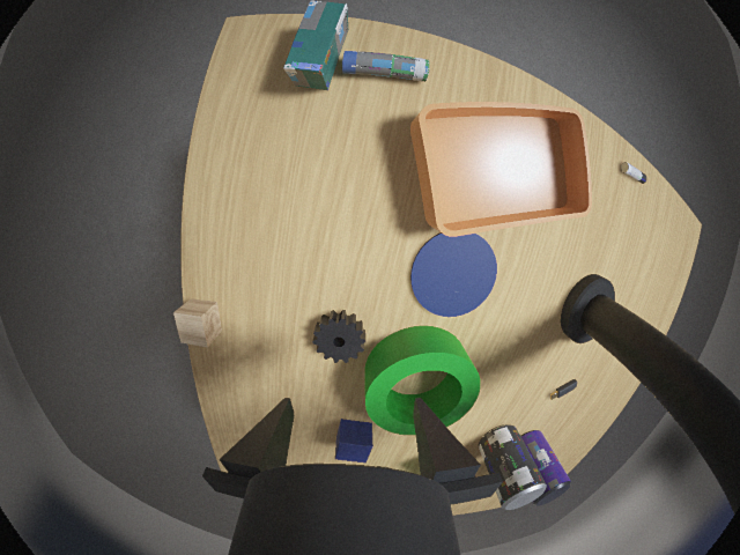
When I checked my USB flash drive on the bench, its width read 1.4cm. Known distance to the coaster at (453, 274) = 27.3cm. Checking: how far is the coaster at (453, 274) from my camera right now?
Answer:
27.3cm
